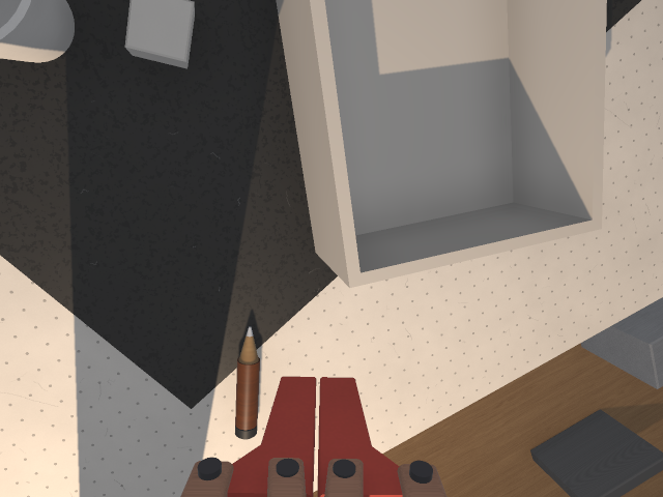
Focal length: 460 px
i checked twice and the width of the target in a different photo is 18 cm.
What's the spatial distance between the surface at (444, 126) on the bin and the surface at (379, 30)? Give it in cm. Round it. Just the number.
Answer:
8
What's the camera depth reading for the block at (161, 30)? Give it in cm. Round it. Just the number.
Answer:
25
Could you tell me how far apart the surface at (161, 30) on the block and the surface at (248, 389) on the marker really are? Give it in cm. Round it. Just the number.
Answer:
24
